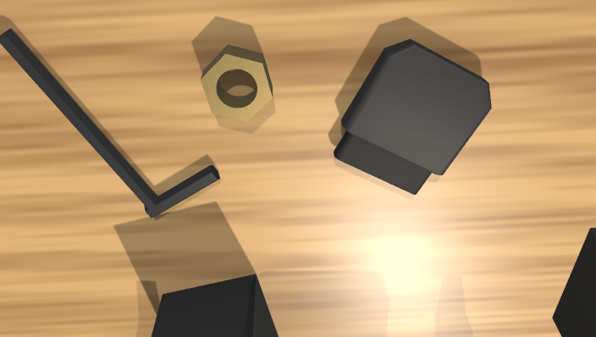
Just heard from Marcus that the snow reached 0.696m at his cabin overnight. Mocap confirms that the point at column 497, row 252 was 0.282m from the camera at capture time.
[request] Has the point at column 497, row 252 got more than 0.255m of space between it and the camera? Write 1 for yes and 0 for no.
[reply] 1
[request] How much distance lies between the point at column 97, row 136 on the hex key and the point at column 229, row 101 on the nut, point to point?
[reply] 0.059m
